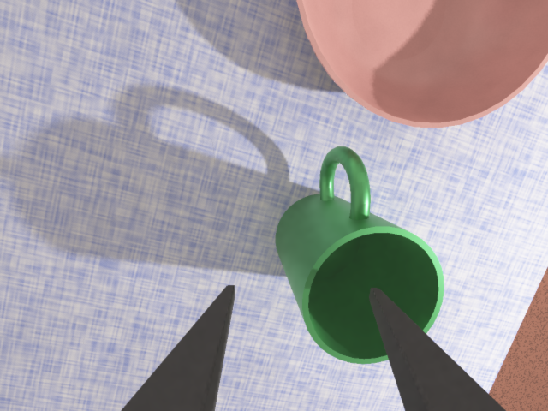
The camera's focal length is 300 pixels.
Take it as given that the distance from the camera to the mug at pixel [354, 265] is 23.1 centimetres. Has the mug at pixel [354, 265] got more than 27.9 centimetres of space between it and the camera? Nope
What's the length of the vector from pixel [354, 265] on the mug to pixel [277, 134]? 11.5 centimetres
